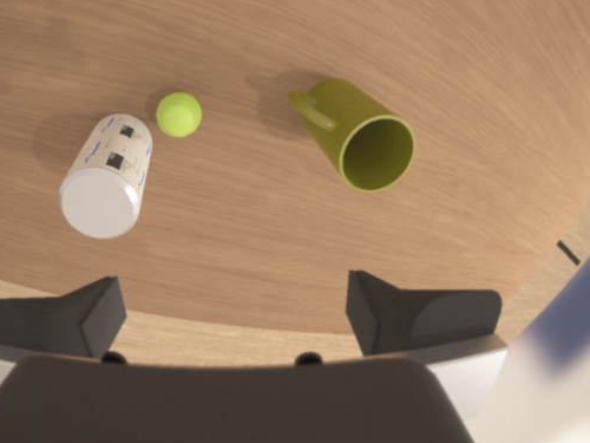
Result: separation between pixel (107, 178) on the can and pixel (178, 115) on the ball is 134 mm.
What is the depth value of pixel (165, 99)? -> 396 mm
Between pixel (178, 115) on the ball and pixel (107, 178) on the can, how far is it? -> 134 mm
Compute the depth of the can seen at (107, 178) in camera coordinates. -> 303 mm
